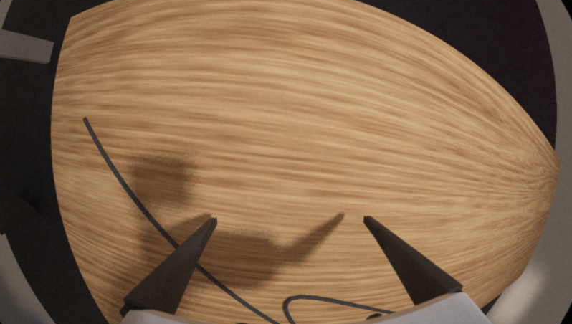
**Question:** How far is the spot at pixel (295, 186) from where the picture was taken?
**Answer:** 149 mm

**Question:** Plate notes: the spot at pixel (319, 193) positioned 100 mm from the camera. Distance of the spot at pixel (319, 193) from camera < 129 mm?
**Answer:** yes

